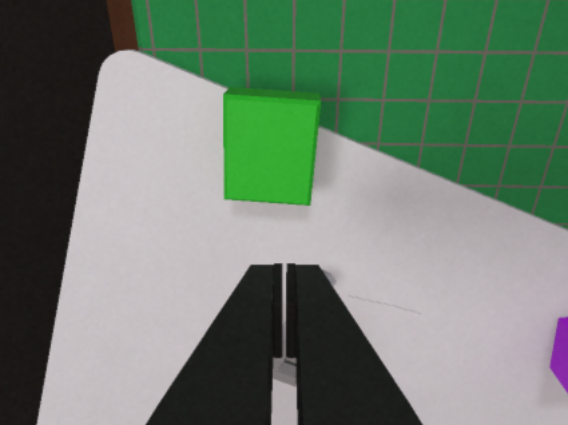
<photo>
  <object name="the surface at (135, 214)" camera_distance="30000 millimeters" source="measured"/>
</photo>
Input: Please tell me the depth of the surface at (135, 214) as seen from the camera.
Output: I think there's been a mix-up: it looks like 153 millimeters, not 30000 millimeters.
